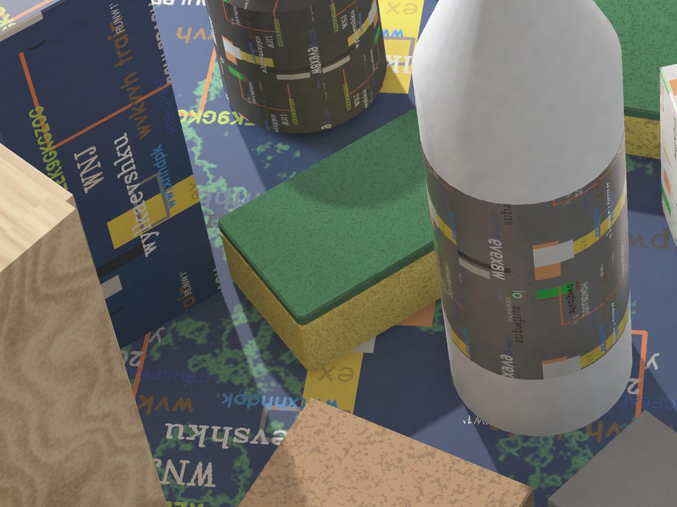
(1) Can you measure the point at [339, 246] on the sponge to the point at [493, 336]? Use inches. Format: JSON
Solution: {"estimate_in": 3.9}
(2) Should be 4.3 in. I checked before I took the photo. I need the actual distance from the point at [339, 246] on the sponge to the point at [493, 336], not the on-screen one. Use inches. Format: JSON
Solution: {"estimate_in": 4.3}
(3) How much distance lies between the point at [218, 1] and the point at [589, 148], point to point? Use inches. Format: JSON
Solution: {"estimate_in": 10.8}
